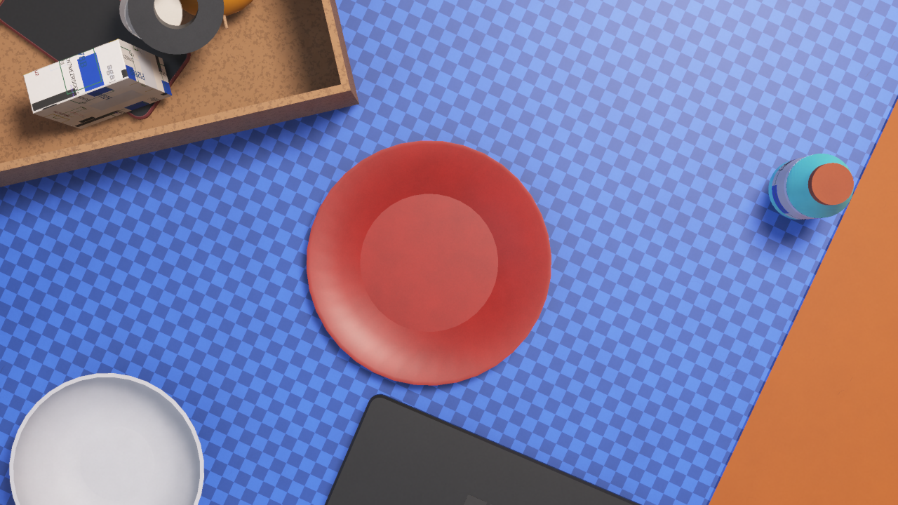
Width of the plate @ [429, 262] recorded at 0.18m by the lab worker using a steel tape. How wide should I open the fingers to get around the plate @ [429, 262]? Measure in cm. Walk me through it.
True span = 18.0 cm (from the question)
So the width is 18.0 cm.
